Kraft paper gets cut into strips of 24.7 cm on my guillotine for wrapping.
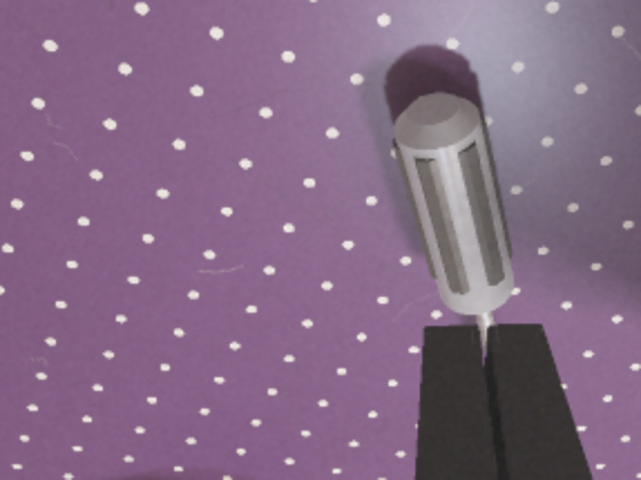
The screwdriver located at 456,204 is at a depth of 16.1 cm.
